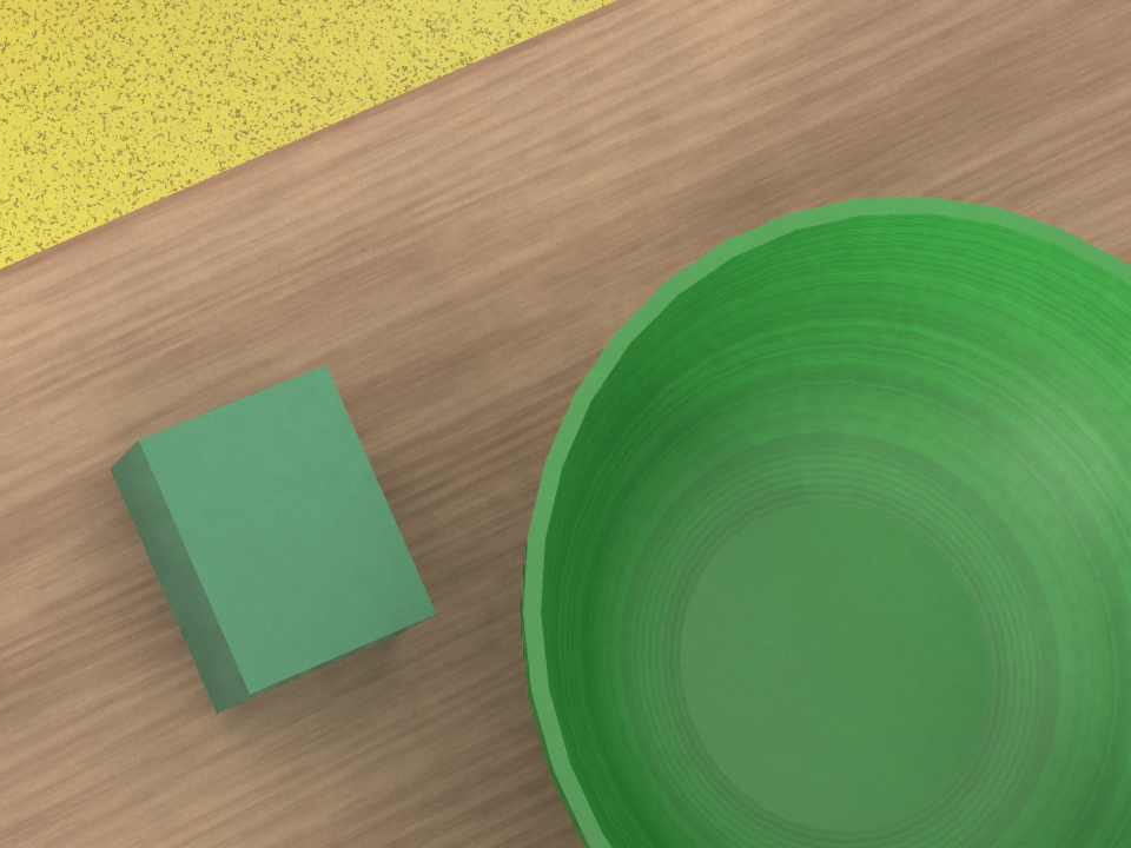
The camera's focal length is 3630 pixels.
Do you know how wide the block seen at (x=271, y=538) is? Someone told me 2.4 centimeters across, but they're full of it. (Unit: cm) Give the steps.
Depth ≈ 61.8 cm
Opposite edges: (160, 584), (379, 489)
Span in the image = √((379 - 160)² + (584 - 489)²) = 239 px
Real span = depth × span in the image / focal length = 61.8 × 239 / 3630 = 4.1 cm
